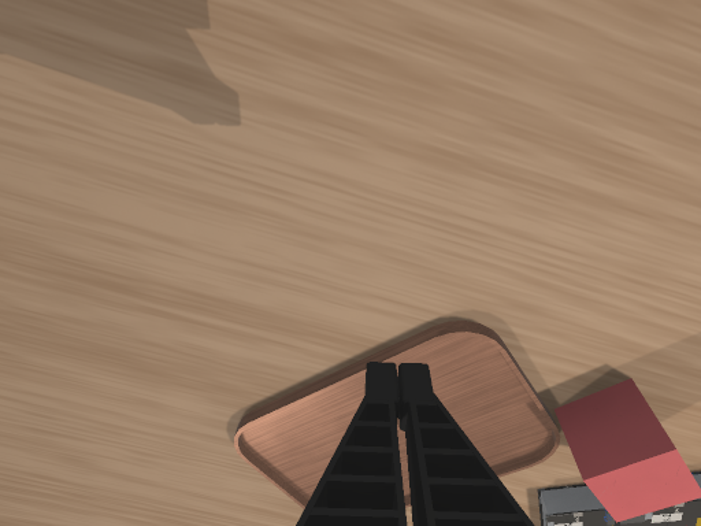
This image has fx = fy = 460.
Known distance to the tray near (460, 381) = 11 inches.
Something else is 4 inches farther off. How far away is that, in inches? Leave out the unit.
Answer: 15
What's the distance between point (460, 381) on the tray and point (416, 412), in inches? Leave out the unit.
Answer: 7
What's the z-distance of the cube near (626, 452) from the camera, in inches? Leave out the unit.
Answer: 10
